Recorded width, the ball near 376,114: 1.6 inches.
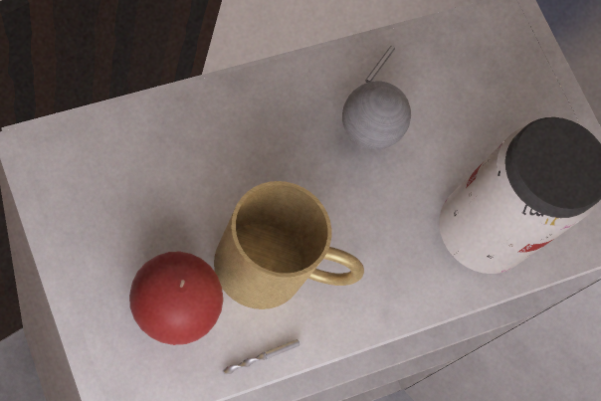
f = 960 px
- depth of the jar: 19.9 inches.
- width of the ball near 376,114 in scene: 1.6 inches.
